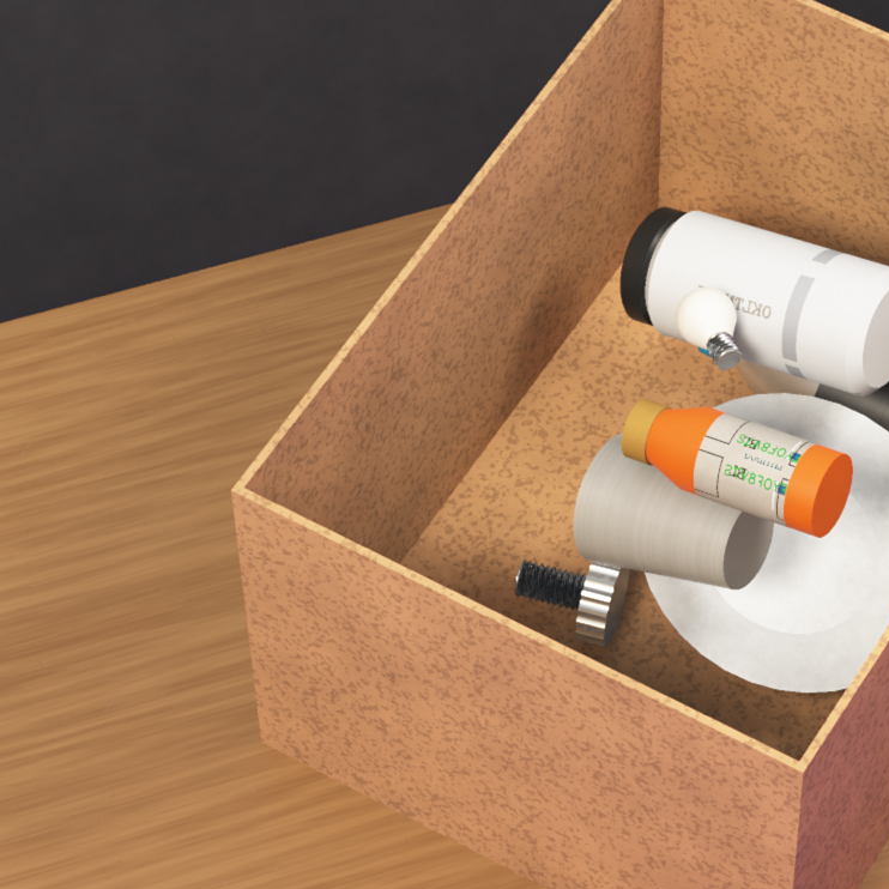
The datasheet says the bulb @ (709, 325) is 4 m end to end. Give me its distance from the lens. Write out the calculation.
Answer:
4 m can't be right, so I'll go by the picture.
True size ≈ 4.0 cm
Endpoints: (684, 296), (739, 351)
Apparent size = √((739 - 684)² + (351 - 296)²) = 78 px
Focal length ≈ 4100 px
Depth = focal length × true size / apparent size = 4100 × 4.0 / 78 = 210.3 cm
